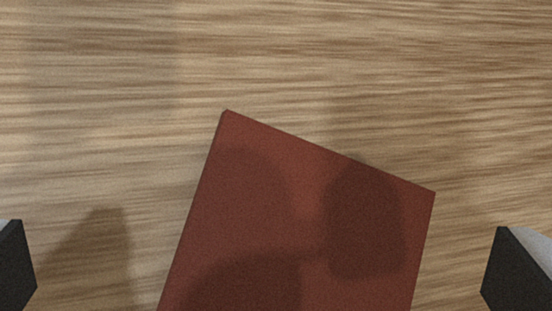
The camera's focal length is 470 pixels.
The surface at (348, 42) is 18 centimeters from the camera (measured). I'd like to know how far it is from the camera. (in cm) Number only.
18
